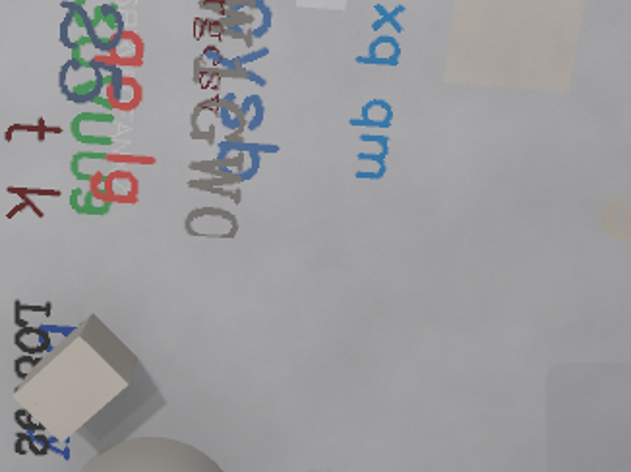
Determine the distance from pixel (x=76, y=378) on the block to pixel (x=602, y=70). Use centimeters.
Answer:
22.5 cm
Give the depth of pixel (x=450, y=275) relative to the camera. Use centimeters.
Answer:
31.8 cm
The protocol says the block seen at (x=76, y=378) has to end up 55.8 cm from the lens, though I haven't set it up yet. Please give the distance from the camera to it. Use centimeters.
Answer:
28.4 cm
